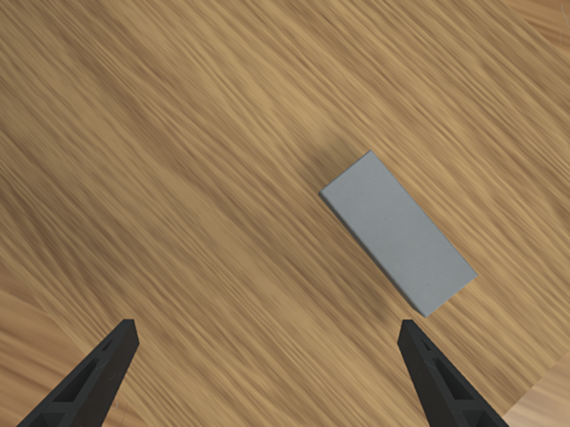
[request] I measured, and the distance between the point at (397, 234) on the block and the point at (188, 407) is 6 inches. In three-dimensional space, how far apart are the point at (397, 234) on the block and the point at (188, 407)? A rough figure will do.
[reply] It's 6 inches, as stated.
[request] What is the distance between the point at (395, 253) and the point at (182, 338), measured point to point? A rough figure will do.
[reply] I get 5 inches.
